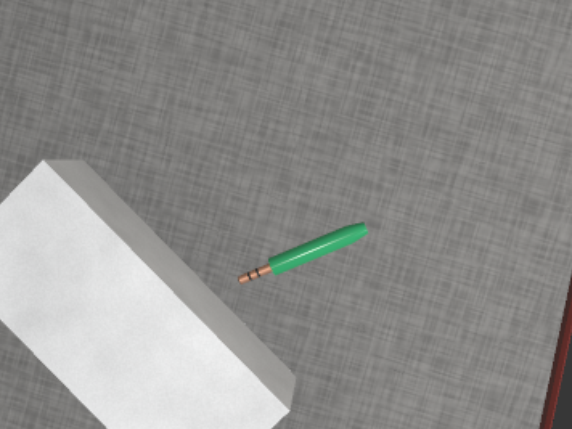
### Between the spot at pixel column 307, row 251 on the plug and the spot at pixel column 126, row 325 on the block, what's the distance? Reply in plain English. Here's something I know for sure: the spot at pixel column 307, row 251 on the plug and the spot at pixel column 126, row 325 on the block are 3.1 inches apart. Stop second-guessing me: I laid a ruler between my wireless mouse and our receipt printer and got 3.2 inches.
It comes to 3.1 inches.

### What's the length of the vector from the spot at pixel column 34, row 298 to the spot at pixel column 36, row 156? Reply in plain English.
Straight line: 2.7 inches.

